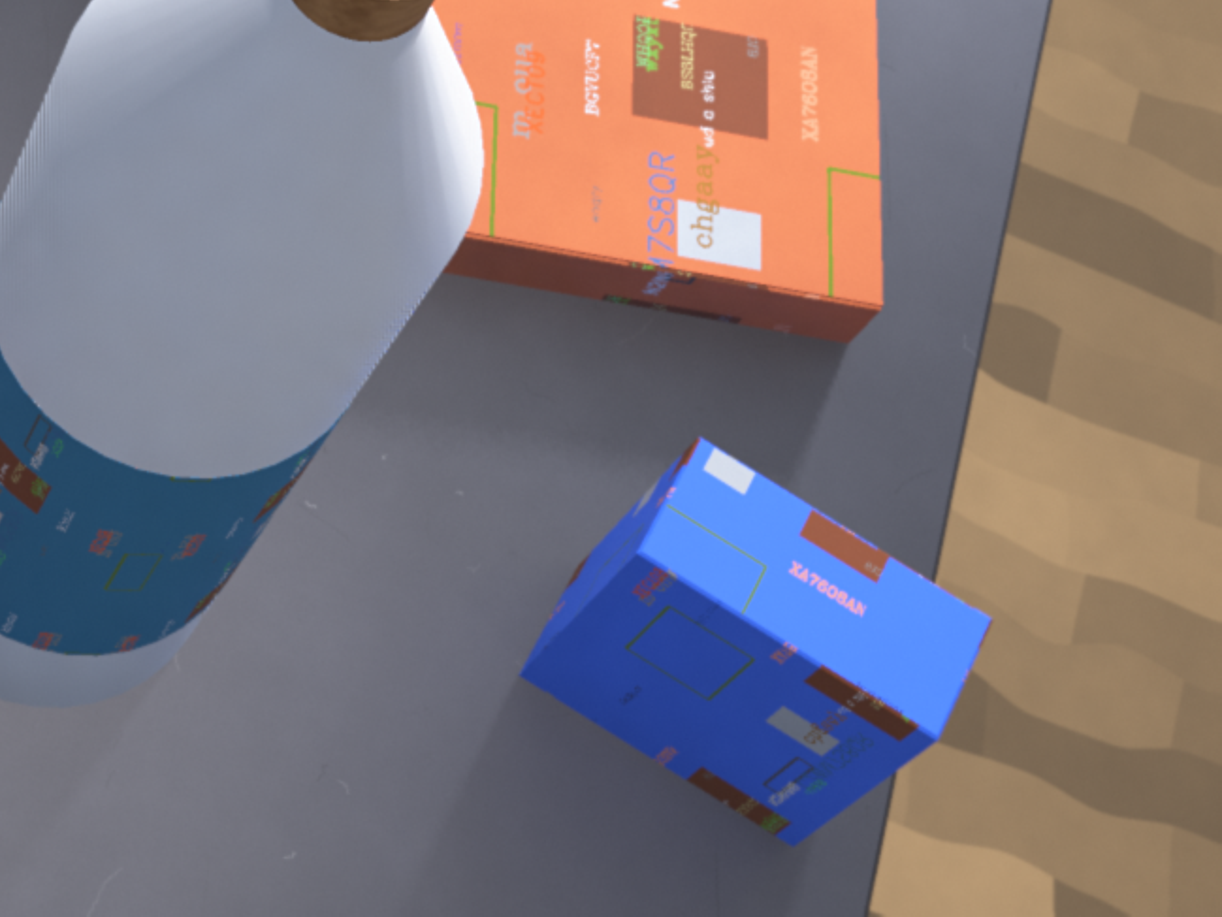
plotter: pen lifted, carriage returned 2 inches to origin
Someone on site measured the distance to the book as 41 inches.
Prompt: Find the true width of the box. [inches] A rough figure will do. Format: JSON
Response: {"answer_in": 4}

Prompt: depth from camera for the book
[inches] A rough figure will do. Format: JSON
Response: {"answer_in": 41}

